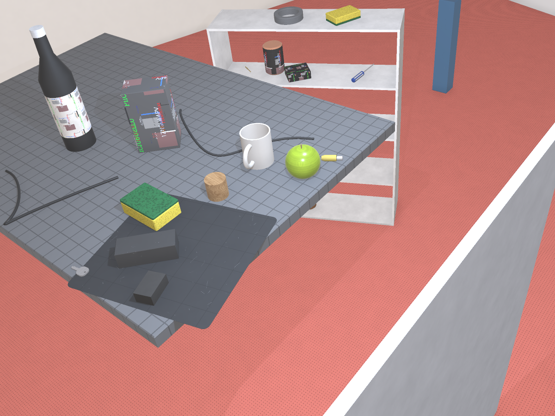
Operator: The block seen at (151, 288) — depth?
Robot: 100.6 centimetres
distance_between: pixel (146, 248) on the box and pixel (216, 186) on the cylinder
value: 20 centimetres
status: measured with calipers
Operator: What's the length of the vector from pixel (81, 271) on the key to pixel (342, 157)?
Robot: 58.2 centimetres
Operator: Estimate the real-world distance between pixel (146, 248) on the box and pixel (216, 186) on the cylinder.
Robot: 20 centimetres
